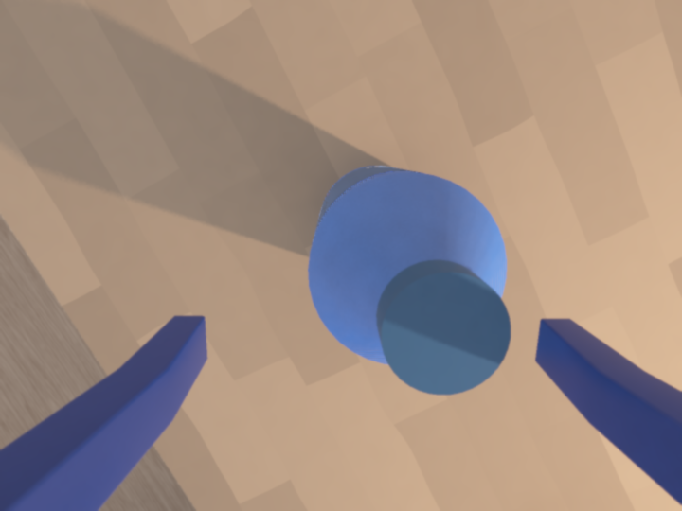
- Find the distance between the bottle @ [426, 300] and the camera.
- 107 millimetres
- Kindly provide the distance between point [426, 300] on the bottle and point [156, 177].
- 234 millimetres
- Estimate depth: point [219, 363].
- 317 millimetres
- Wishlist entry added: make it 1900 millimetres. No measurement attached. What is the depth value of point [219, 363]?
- 317 millimetres
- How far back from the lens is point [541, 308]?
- 312 millimetres
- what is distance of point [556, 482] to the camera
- 339 millimetres
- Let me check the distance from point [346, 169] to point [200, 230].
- 99 millimetres
